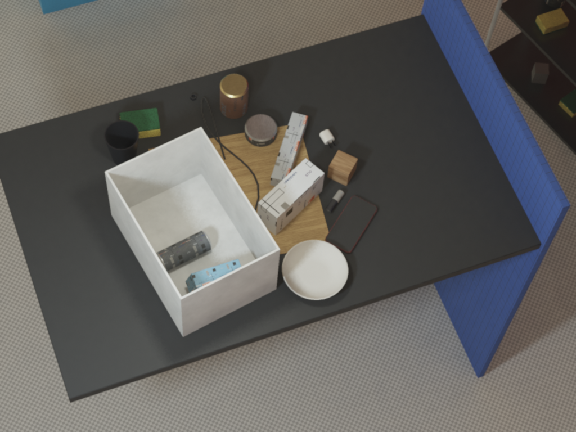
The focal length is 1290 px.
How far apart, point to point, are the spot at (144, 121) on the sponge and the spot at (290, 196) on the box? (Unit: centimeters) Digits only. 45
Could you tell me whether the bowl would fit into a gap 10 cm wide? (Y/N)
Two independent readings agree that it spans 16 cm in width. N
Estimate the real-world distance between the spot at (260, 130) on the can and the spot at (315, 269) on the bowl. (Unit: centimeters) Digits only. 41
